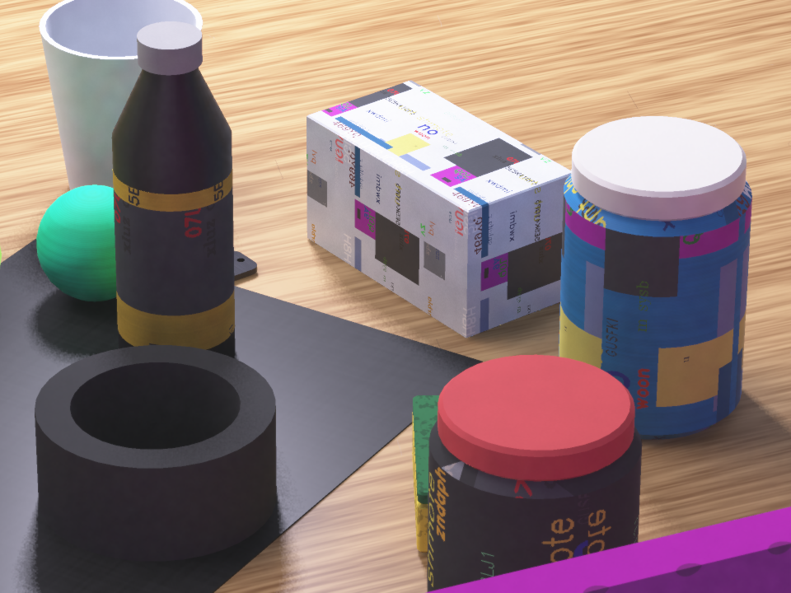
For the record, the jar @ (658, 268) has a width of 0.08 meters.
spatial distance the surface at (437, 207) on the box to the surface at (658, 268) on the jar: 0.15 meters
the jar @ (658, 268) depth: 1.71 meters
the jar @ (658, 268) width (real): 0.08 meters
